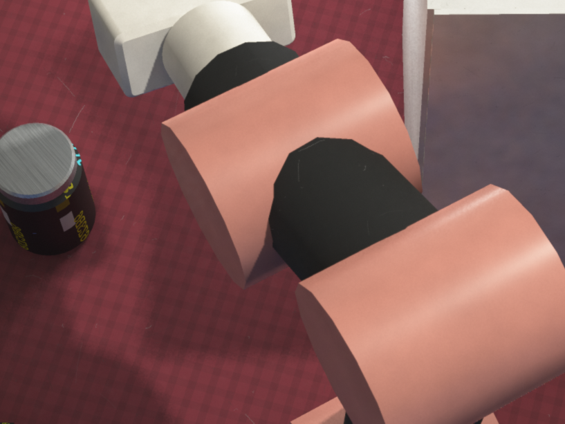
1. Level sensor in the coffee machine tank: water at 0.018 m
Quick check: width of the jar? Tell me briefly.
Probably around 0.07 m.
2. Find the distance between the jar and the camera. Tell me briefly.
Somewhere near 1.34 m.
